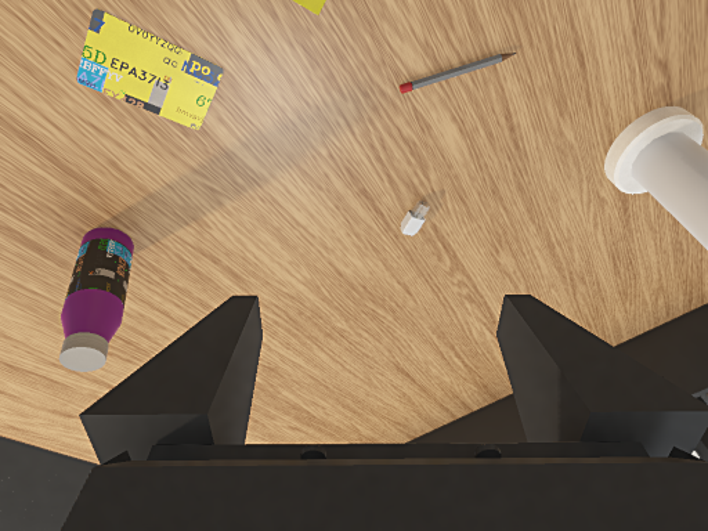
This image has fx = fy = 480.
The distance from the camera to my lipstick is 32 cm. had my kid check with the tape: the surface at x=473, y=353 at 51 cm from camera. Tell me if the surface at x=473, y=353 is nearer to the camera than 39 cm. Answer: no
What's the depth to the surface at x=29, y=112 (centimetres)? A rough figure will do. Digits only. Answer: 25
